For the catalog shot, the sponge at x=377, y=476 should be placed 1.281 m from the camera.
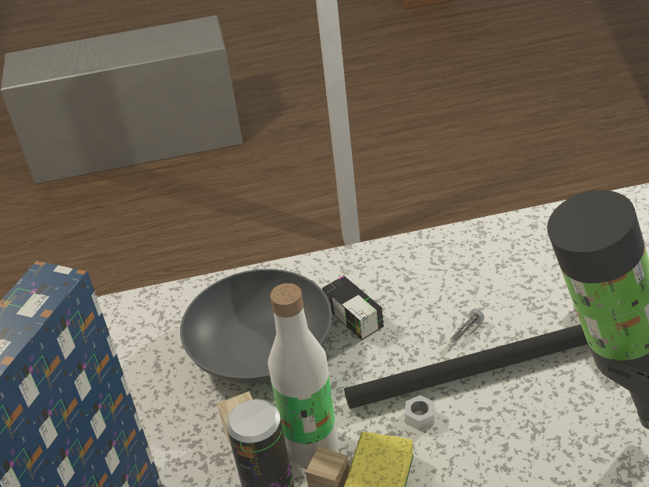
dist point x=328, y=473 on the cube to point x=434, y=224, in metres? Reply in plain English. The segment joining point x=328, y=473 on the cube and point x=434, y=224 has a length of 1.82 m.
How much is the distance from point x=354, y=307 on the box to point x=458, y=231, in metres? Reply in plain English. Measured in 3D, the distance from point x=354, y=307 on the box to point x=458, y=231 is 0.229 m.
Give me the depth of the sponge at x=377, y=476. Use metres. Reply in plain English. Along the camera's viewing axis, the sponge at x=377, y=476 is 0.974 m out.
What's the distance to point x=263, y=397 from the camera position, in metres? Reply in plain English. Point x=263, y=397 is at a depth of 1.108 m.
